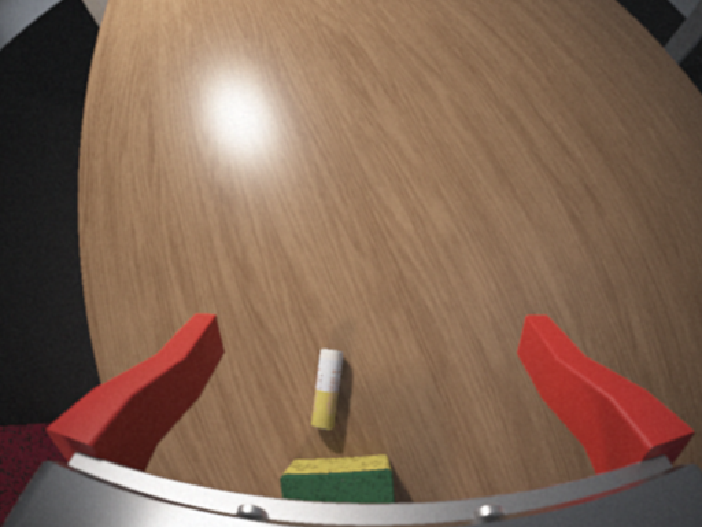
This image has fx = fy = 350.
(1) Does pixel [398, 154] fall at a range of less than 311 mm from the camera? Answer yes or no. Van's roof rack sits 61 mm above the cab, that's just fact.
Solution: yes
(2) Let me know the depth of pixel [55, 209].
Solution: Around 1243 mm.
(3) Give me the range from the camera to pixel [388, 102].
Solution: I'd say 284 mm.
